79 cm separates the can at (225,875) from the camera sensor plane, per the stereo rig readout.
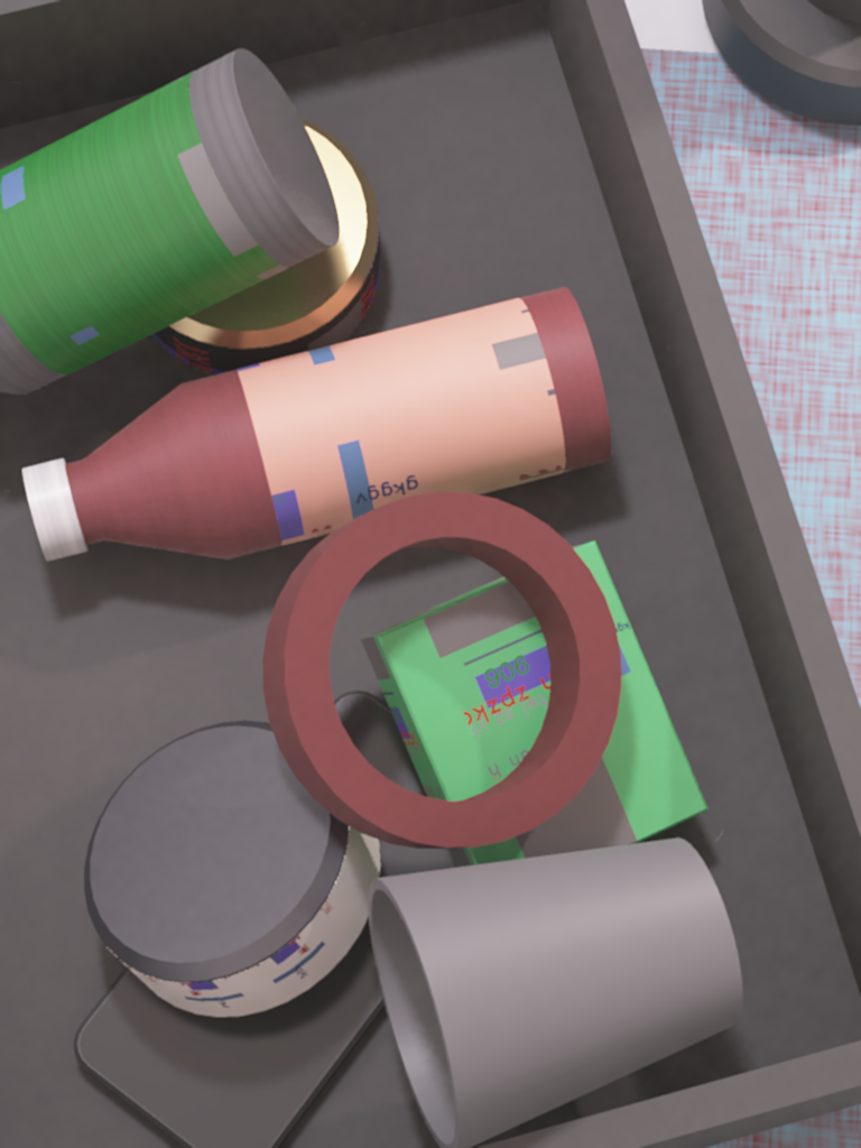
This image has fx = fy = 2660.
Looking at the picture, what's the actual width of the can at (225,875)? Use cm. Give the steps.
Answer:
Distance = 79.0 cm (your figure)
Edge pixels: (130, 773), (322, 979)
Size in the image = sqrt((322 - 130)^2 + (979 - 773)^2) = 282 px
Actual size = distance * size in the image / focal length = 79.0 * 282 / 2660 = 8.4 cm
